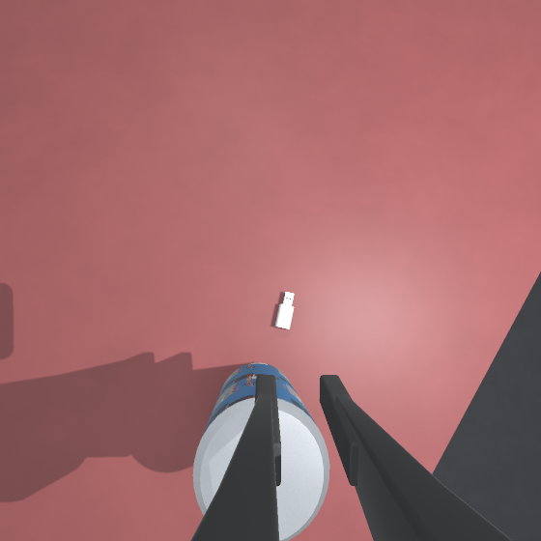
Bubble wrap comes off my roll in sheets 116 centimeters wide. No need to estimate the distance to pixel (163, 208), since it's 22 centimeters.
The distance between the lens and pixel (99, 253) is 21 centimeters.
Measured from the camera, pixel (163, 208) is 22 centimeters away.
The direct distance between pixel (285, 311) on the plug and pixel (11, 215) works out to 21 centimeters.
